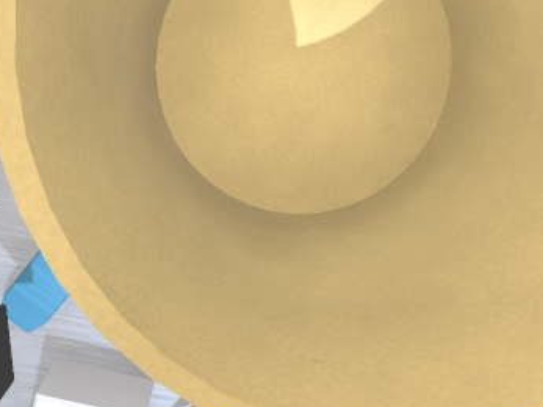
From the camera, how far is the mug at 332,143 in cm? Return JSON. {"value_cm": 12.8}
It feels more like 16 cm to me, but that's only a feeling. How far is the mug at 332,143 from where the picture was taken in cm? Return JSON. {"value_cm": 12.8}
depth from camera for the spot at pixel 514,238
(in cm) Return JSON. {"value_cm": 8.2}
